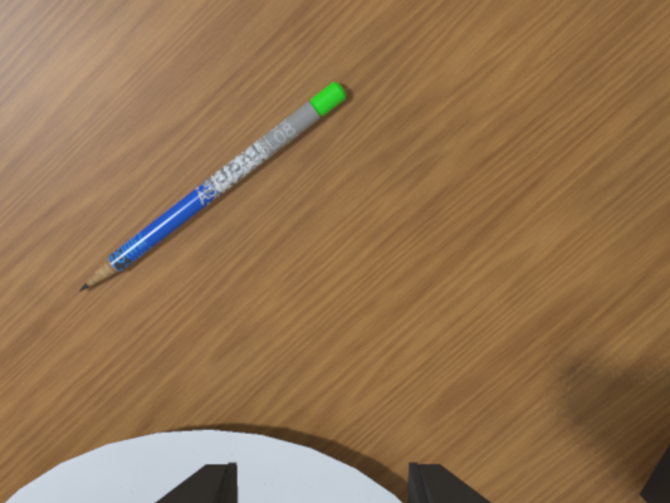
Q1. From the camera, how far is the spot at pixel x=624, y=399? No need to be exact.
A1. around 11 inches

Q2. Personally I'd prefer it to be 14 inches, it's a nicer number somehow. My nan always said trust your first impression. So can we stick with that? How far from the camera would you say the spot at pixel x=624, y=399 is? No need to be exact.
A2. around 11 inches

